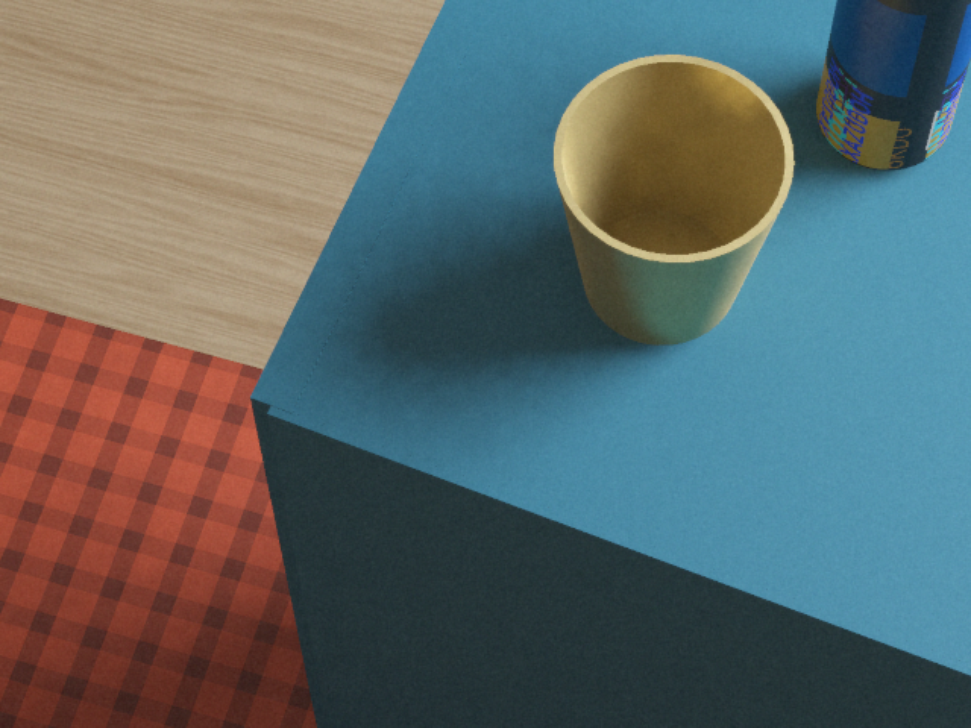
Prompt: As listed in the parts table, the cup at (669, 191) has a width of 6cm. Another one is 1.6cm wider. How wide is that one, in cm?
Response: That would be 7.6cm.

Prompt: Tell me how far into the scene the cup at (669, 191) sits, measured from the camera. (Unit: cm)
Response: It's 75.8cm away.

